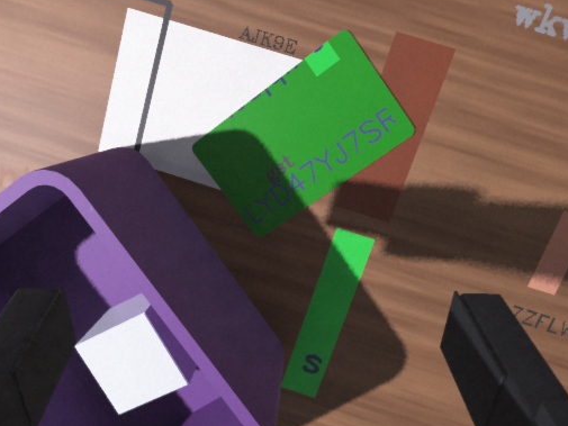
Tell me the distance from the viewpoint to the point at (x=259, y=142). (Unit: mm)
214 mm.
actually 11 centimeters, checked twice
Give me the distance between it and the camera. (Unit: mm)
110 mm.
